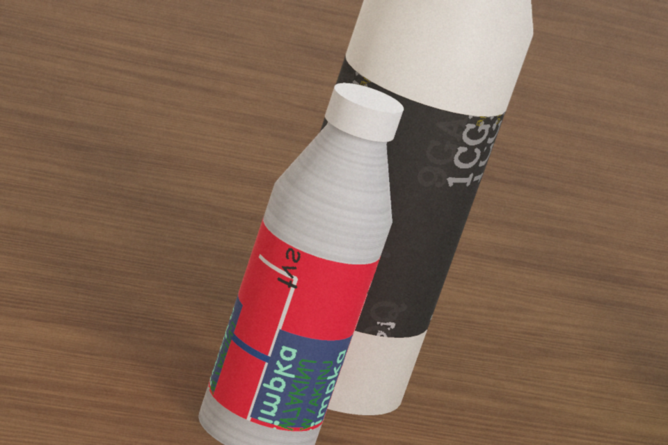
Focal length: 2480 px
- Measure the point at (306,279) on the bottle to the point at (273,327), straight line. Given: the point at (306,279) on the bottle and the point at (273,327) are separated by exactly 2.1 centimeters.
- 2.1 centimeters
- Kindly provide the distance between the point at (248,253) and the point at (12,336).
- approximately 17.2 centimeters
